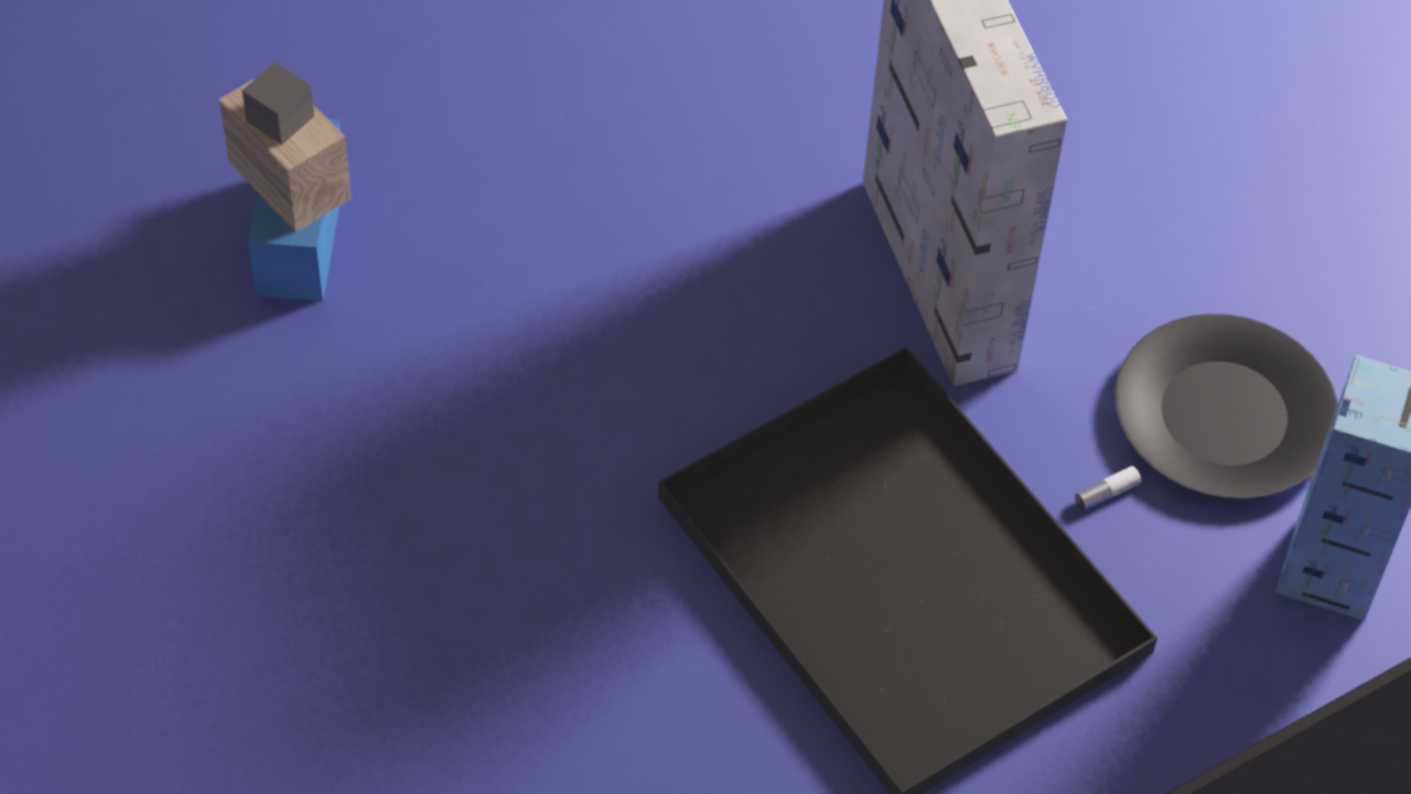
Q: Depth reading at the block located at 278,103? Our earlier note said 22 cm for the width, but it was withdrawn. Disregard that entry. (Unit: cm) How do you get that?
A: Actual size ~ 4.8 cm
Edge pixels: (254, 79), (301, 126)
Size in pixels = sqrt((301 - 254)**2 + (126 - 79)**2) = 66 px
Focal length ~ 3070 px
Depth = focal length * actual size / size in pixels = 3070 * 4.8 / 66 = 223.3 cm
